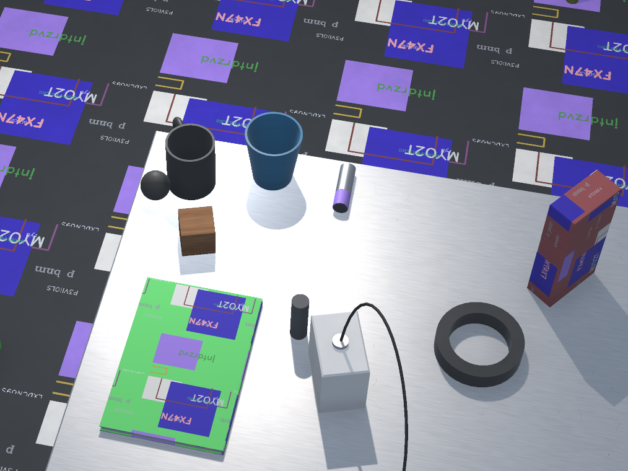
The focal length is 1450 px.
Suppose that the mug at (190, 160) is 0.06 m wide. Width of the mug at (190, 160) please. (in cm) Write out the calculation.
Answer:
True size ≈ 6.0 cm (as stated)
No estimate is needed, so the answer is 6.0 cm.
